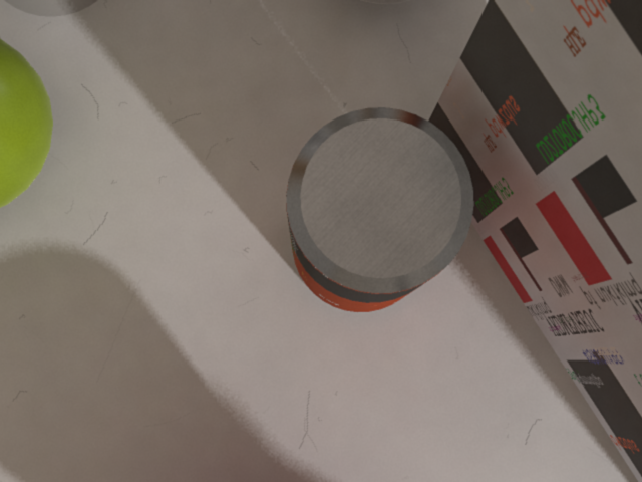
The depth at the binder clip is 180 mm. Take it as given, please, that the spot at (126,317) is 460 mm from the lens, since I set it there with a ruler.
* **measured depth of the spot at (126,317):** 460 mm.
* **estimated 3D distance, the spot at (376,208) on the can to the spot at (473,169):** 87 mm.
